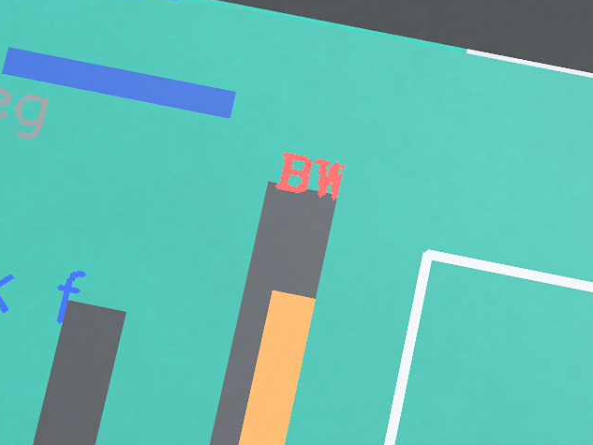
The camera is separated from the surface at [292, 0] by 60.6 centimeters.
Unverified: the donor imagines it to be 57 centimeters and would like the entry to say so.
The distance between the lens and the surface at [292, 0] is 60.6 centimeters.
